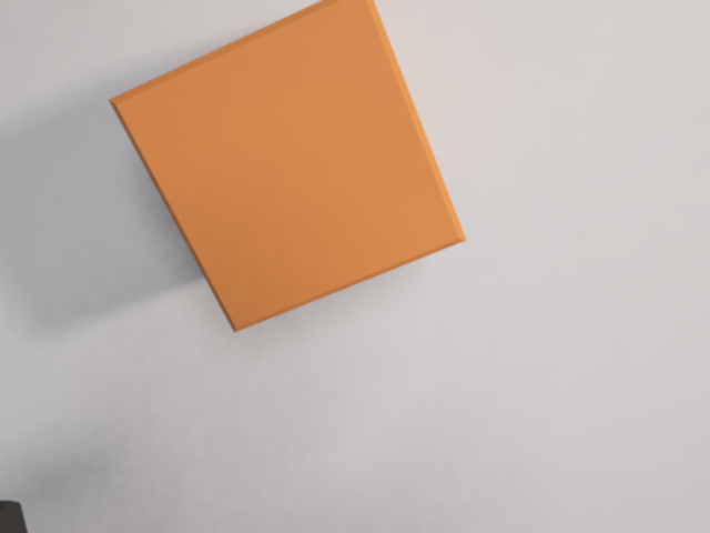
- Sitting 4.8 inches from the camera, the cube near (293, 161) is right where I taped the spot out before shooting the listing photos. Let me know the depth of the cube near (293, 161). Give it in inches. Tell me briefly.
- The stated value is 4.8 inches.
